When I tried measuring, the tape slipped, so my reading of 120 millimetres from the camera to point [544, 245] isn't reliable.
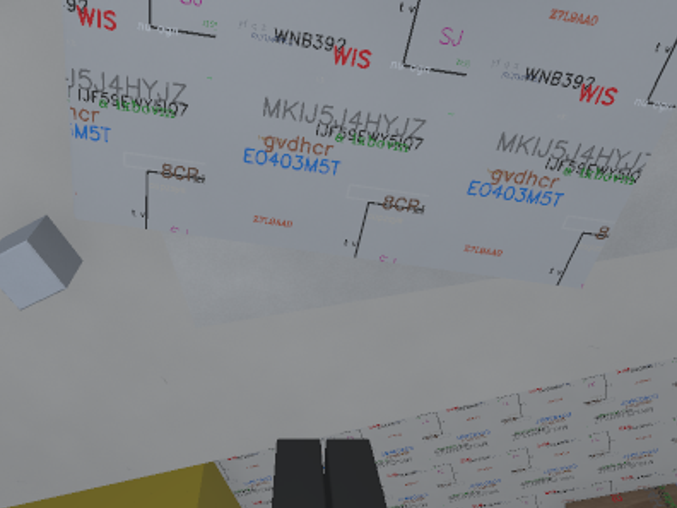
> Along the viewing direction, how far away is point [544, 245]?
191 millimetres
